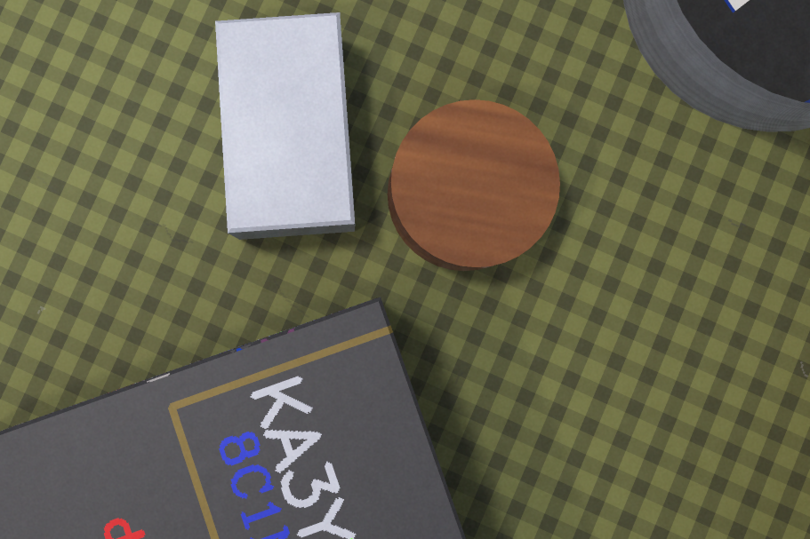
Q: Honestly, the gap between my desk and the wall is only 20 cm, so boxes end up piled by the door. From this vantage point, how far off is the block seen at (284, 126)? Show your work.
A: Physical size ≈ 3.3 cm
Endpoints: (222, 130), (347, 121)
Size in the image = √((347 - 222)² + (130 - 121)²) = 125 px
Focal length ≈ 1030 px
Depth = focal length · physical size / size in the image = 1030 · 3.3 / 125 = 27.2 cm
